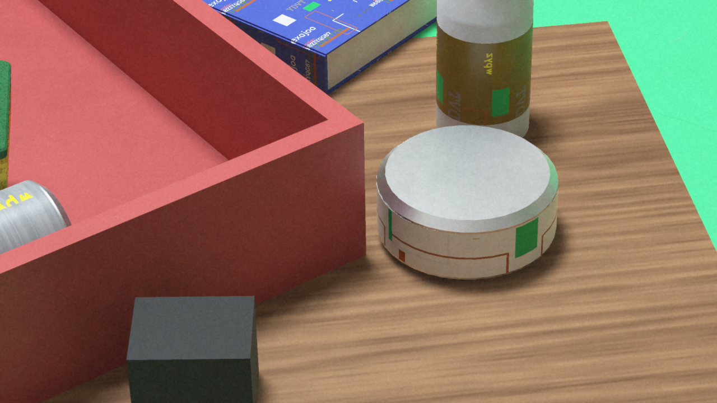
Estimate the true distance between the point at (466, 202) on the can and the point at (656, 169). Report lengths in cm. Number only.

12.7

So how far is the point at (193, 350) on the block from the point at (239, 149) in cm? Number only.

18.8

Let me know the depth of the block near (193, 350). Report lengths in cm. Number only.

83.9

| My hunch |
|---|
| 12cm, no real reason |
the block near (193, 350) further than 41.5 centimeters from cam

Yep

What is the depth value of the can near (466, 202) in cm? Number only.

93.3

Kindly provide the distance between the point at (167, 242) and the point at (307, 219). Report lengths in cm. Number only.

7.6

